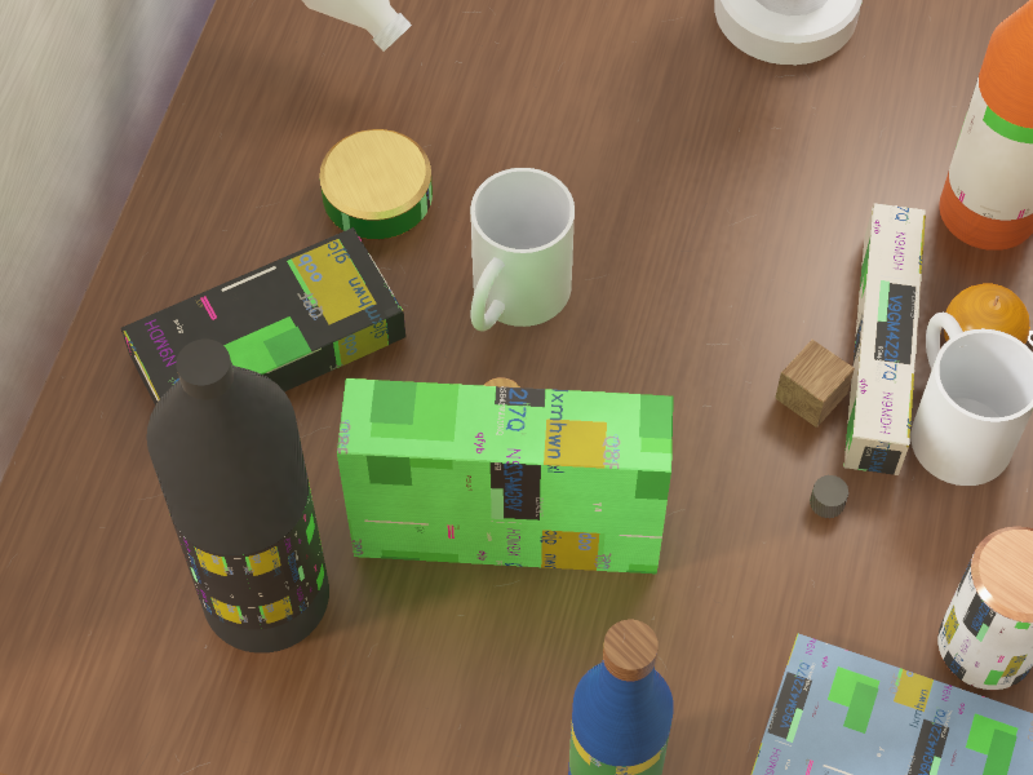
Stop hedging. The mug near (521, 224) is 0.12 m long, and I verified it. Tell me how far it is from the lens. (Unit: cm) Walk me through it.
Actual span ≈ 12.0 cm (your figure)
Edges: (521, 168), (523, 326)
Apparent span = sqrt((523 - 521)^2 + (326 - 168)^2) = 158 px
Focal length ≈ 1970 px
Depth = focal length * actual span / apparent span = 1970 * 12.0 / 158 = 149.6 cm
